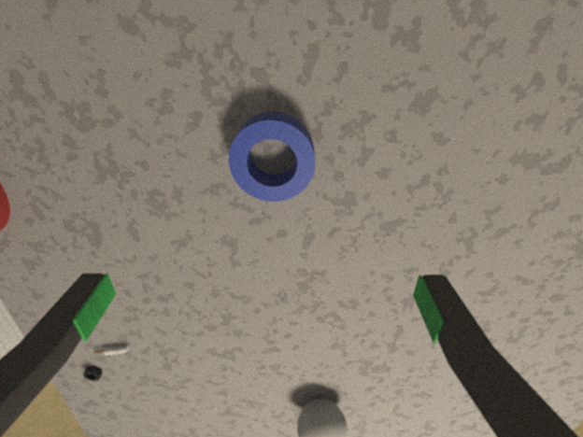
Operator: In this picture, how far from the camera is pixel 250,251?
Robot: 26.5 centimetres
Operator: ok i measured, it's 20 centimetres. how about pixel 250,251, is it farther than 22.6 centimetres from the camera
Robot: no
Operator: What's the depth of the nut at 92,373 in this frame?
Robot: 26.5 centimetres
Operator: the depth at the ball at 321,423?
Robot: 25.9 centimetres
